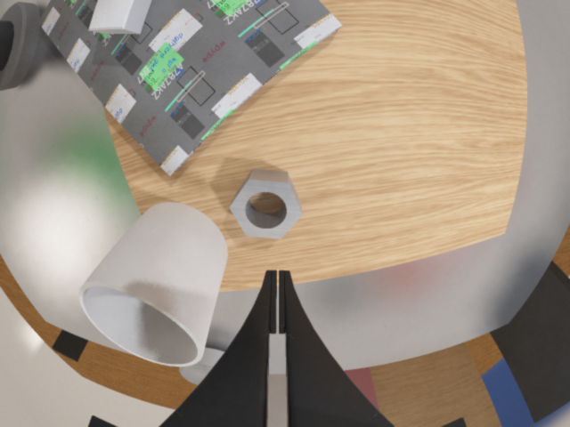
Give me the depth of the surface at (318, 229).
~170 millimeters
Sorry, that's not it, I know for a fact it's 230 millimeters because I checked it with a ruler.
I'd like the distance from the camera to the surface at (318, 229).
230 millimeters
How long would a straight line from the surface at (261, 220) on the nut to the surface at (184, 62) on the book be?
~148 millimeters
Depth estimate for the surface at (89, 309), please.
~136 millimeters
